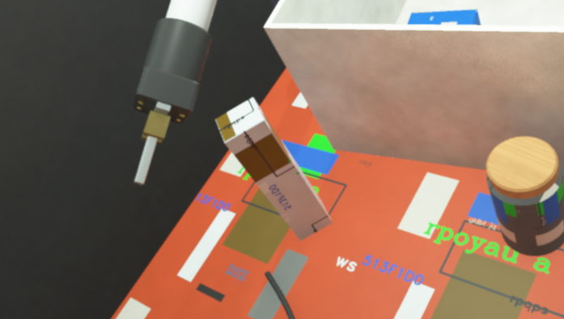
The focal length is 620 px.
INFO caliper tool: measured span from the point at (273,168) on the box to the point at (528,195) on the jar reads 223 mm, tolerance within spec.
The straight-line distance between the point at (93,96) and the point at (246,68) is 318 mm.
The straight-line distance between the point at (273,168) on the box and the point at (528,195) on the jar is 223 mm.
